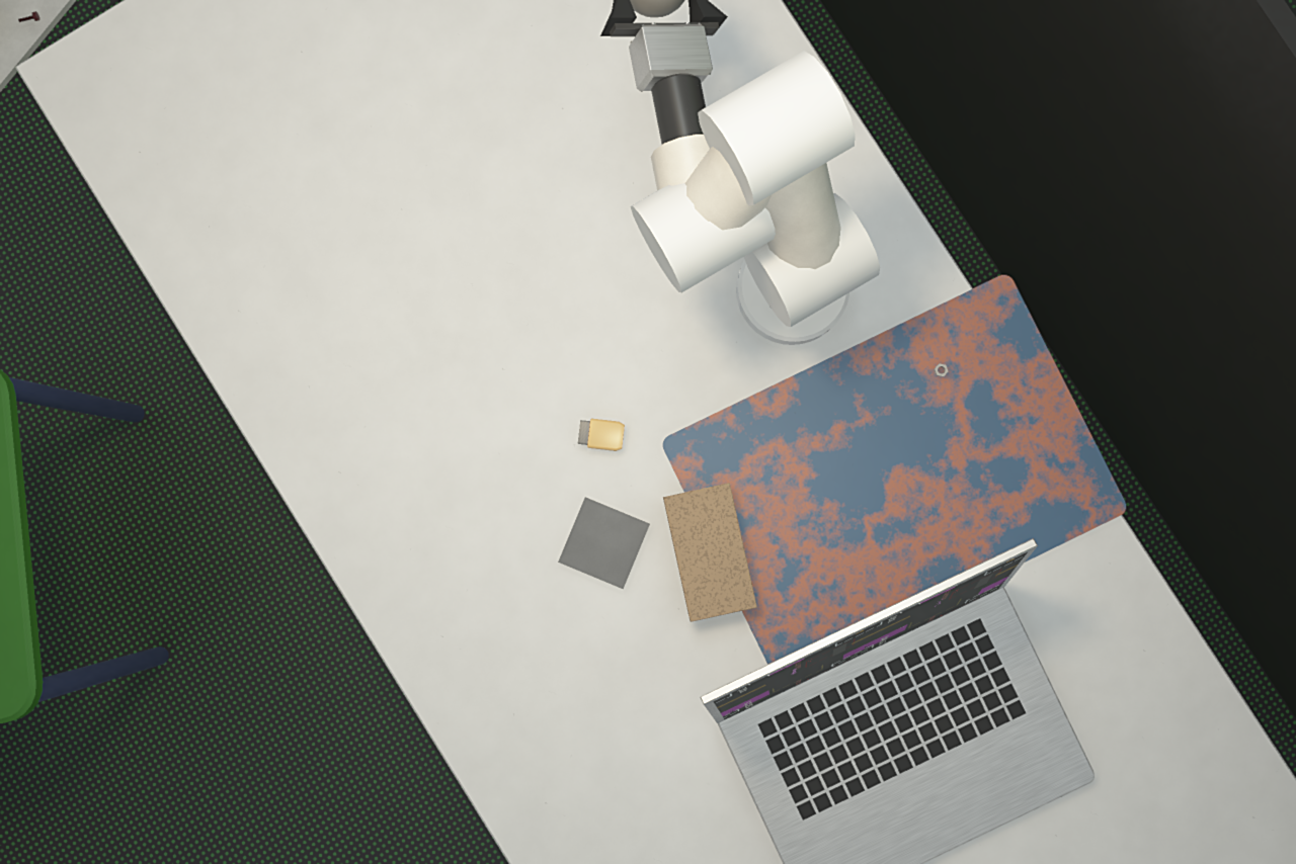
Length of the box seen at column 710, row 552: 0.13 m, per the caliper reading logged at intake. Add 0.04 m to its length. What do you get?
0.17 m
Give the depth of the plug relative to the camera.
1.38 m
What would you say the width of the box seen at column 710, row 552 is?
0.07 m
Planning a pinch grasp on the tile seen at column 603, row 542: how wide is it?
0.07 m
